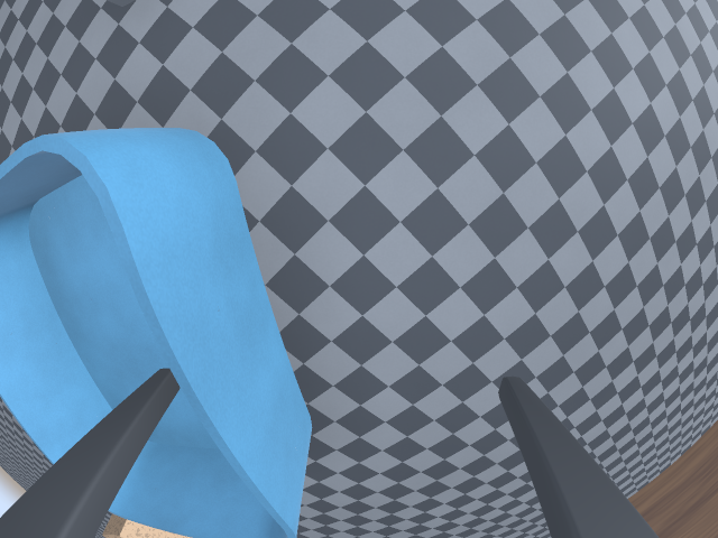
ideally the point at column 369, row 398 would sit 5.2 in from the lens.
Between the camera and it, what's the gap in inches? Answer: around 5.4 in
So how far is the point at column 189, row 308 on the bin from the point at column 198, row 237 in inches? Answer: around 0.7 in
